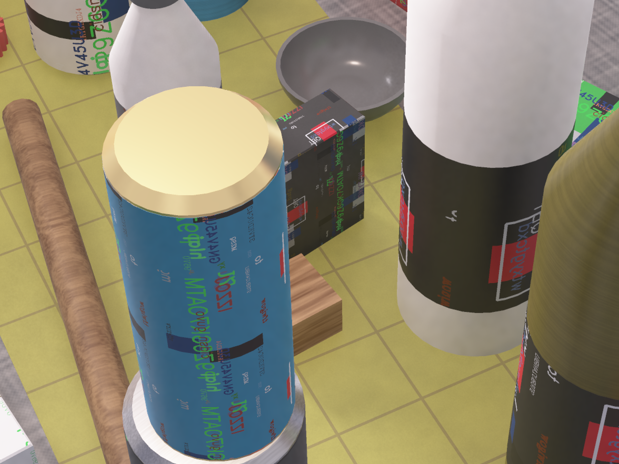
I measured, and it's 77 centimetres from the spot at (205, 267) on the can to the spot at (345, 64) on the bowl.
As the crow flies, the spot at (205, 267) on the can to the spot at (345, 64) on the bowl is 77 centimetres.
